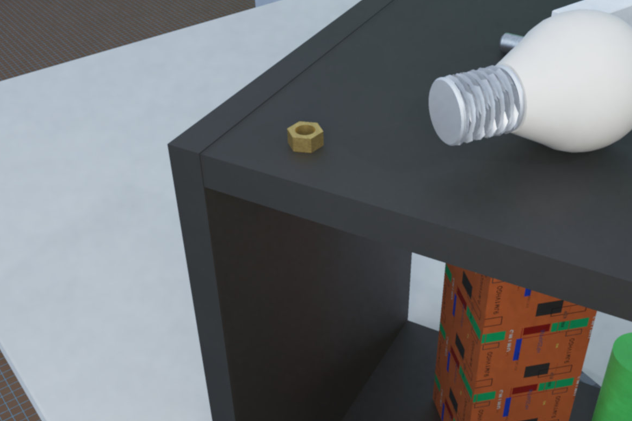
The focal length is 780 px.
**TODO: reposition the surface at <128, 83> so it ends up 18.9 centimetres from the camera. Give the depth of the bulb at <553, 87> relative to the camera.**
~27.4 centimetres

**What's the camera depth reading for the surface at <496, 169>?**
~29.8 centimetres

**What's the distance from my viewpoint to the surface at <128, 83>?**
~105.3 centimetres

